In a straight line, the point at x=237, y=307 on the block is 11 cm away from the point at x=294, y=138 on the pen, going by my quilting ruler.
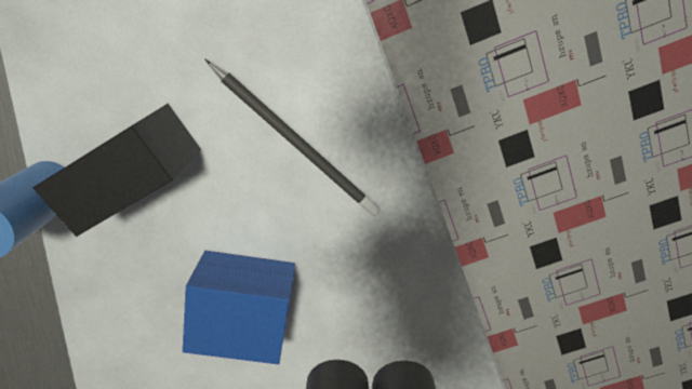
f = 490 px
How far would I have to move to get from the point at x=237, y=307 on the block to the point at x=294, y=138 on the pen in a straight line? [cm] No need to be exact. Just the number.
11
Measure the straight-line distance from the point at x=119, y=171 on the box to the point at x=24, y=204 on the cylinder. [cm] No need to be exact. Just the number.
6
